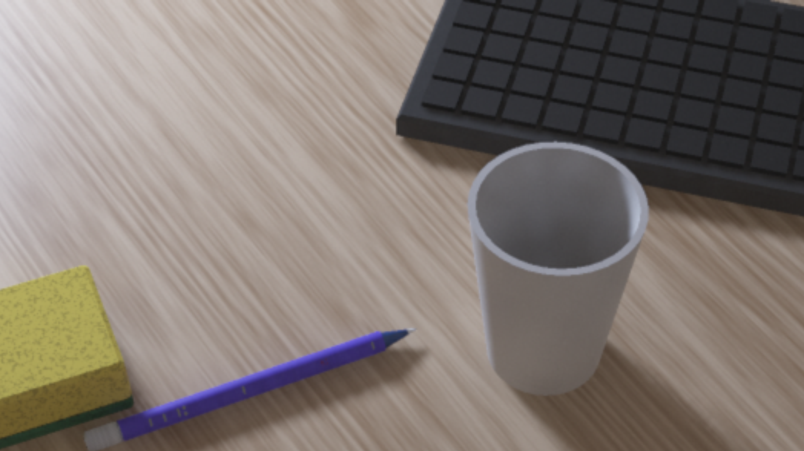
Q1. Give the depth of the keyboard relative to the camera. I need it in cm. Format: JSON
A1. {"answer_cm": 73}

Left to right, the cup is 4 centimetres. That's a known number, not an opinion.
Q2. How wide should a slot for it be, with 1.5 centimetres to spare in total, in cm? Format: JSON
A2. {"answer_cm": 5.5}

